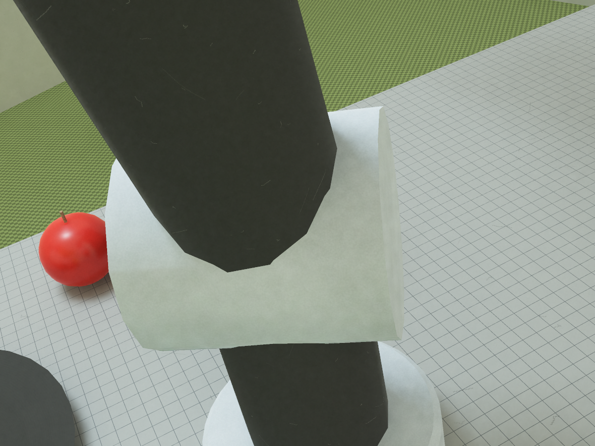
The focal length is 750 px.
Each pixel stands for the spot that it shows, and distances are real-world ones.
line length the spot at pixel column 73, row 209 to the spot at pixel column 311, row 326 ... 1847mm
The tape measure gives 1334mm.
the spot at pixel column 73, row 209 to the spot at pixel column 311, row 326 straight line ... 1334mm
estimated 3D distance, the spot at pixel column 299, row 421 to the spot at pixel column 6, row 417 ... 174mm
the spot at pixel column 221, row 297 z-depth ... 217mm
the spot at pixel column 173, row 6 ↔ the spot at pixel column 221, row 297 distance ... 100mm
